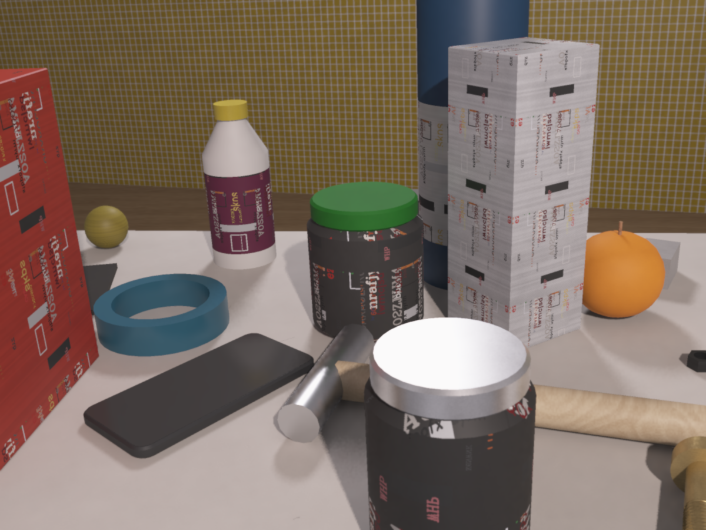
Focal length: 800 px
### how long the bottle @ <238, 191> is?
153 millimeters

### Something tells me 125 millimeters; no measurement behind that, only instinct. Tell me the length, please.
153 millimeters

